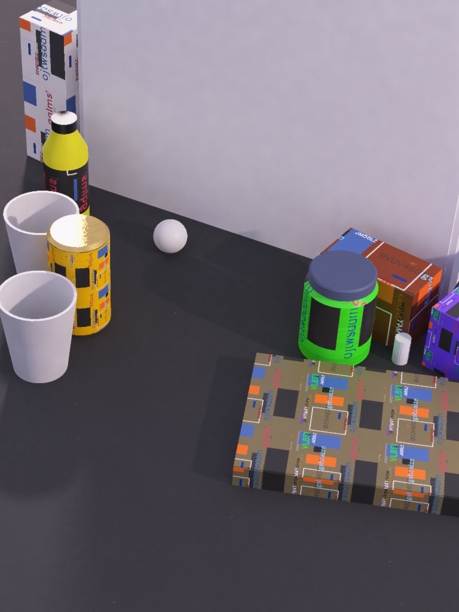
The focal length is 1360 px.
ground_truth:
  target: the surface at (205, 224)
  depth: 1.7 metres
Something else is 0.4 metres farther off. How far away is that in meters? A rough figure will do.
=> 2.1 metres
